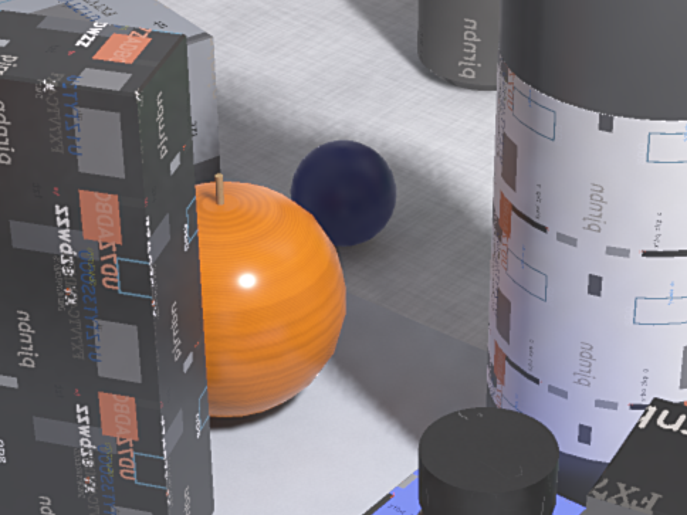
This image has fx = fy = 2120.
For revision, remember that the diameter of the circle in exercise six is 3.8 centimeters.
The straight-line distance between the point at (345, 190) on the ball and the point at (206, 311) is 13 centimeters.
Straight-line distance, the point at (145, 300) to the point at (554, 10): 14 centimeters.
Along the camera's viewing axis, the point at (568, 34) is 56 centimeters out.
